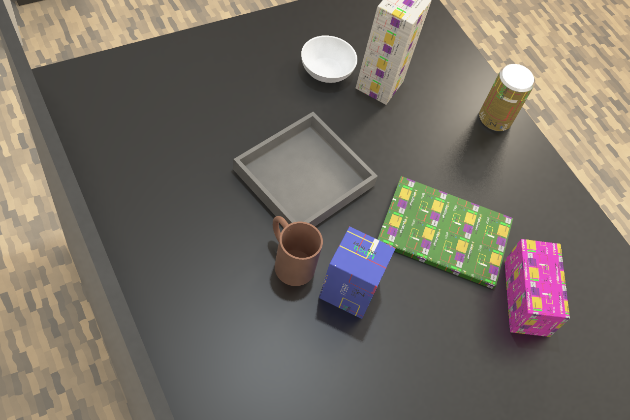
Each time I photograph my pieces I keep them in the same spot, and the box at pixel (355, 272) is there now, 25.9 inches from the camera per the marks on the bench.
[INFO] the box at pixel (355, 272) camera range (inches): 25.9
